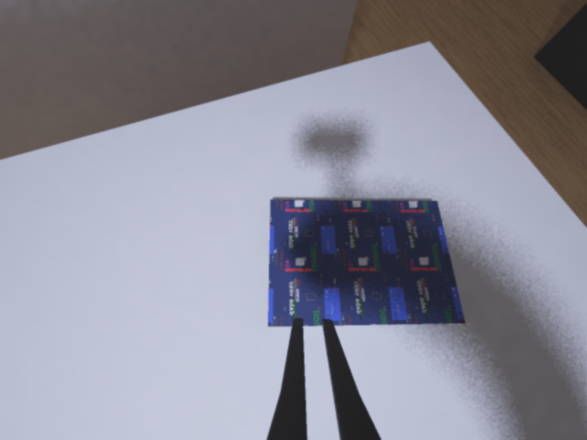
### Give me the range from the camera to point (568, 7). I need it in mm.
1697 millimetres

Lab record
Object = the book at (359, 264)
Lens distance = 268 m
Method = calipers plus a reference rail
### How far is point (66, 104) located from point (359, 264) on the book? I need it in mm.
637 millimetres

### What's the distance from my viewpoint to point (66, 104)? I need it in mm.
506 millimetres

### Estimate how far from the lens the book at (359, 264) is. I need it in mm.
I think there's been a mix-up: it looks like 268 millimetres, not 268 m.

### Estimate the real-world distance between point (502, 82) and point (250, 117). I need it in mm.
1746 millimetres

